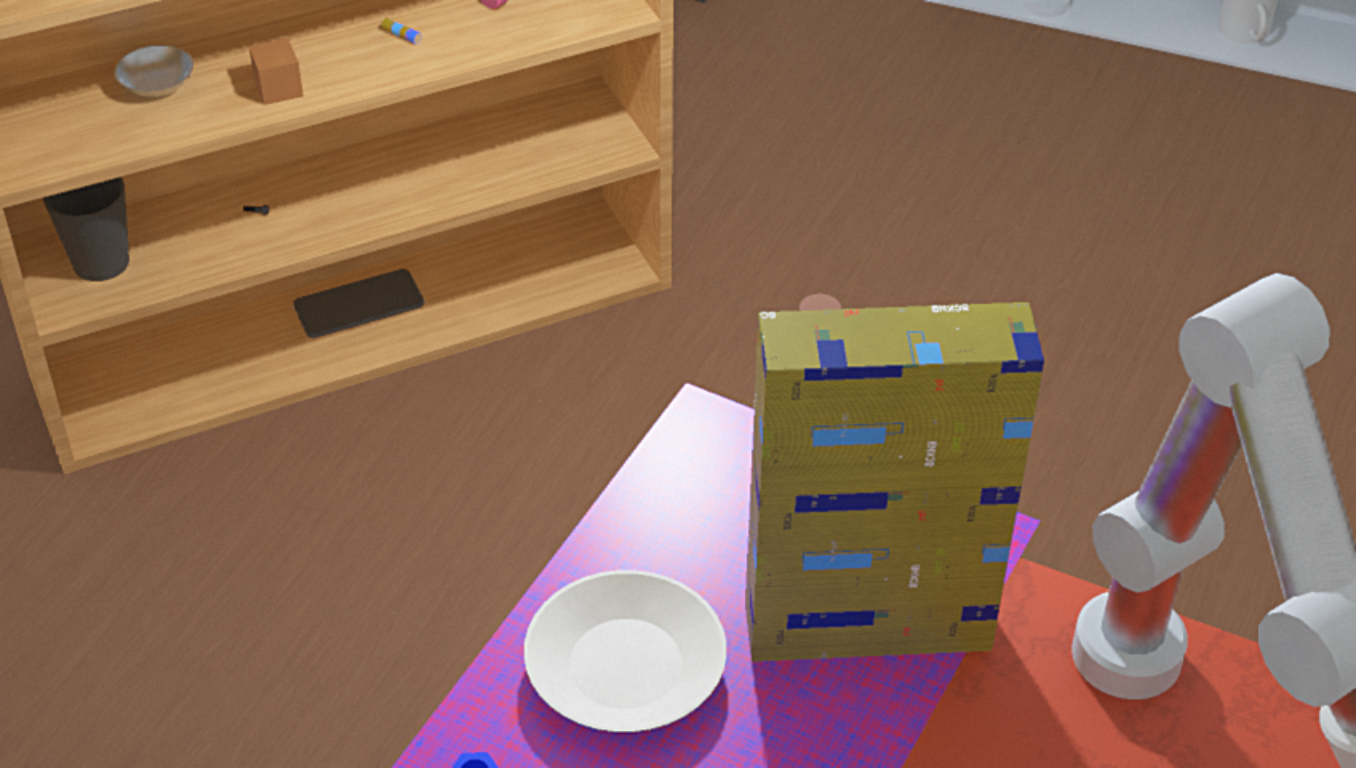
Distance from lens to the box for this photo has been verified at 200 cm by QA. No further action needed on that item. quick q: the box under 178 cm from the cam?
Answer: no
